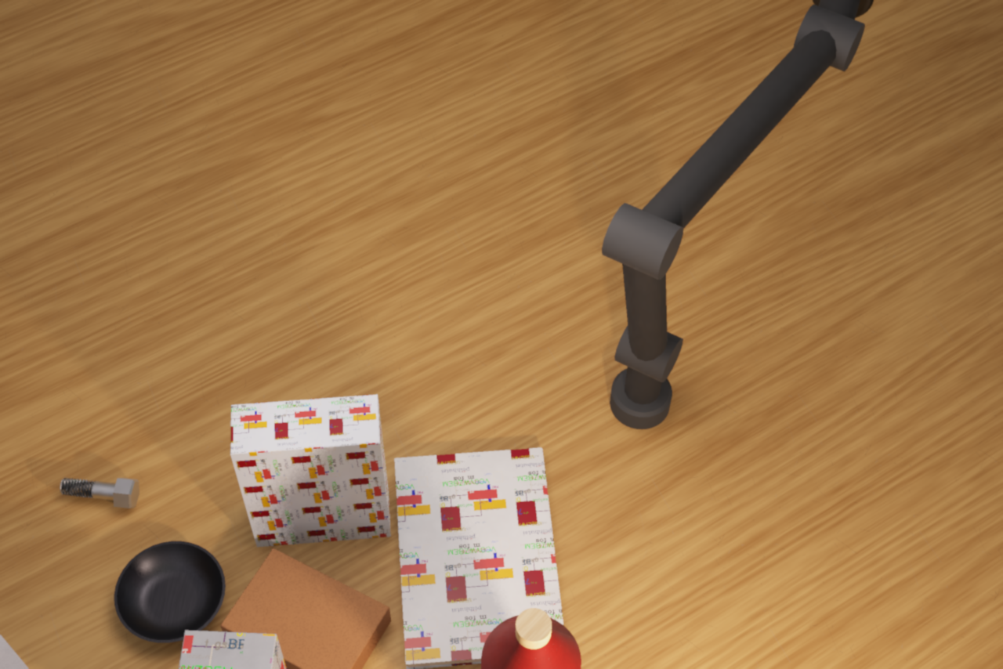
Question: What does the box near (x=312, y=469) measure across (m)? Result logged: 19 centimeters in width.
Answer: 0.19 metres

